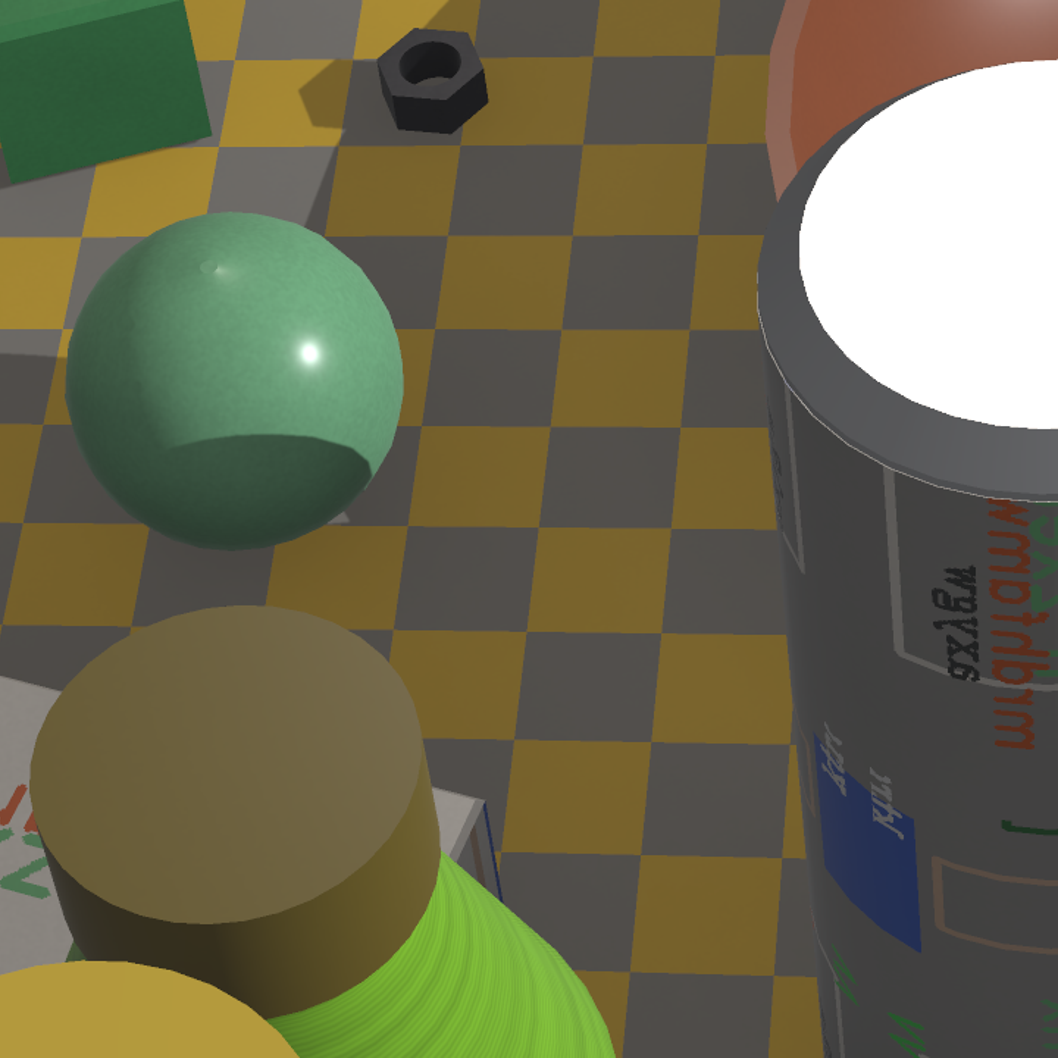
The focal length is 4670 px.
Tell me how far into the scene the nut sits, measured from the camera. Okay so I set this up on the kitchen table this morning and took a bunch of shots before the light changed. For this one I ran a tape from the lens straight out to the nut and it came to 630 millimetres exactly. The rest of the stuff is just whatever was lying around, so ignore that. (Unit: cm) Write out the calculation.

Depth = 63.0 cm (your figure)
Answer: 63.0 cm
